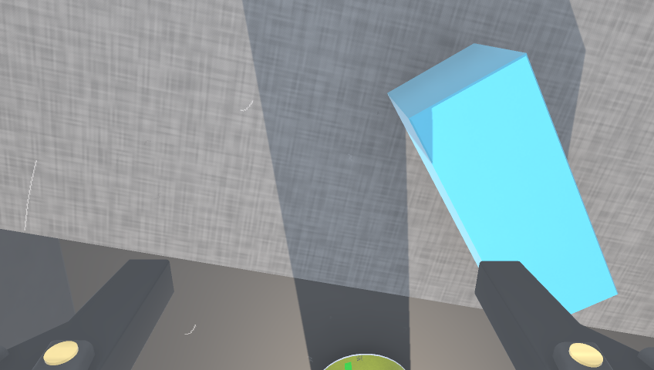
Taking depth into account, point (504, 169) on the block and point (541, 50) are 62 mm apart.
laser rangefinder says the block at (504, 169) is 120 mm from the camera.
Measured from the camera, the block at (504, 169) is 120 mm away.
